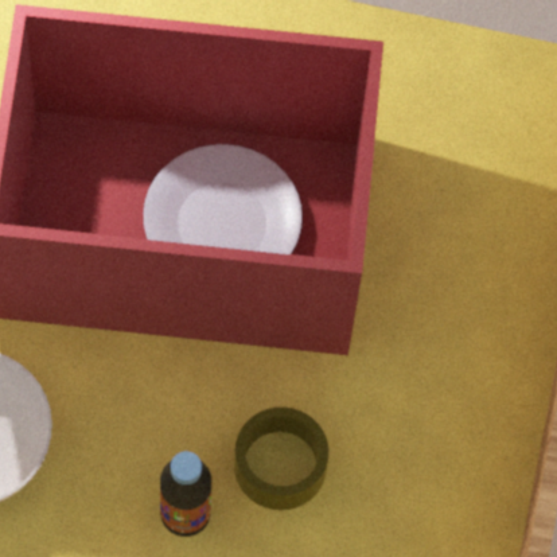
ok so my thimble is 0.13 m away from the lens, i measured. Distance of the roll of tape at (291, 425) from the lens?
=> 2.71 m
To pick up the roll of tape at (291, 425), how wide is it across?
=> 0.1 m
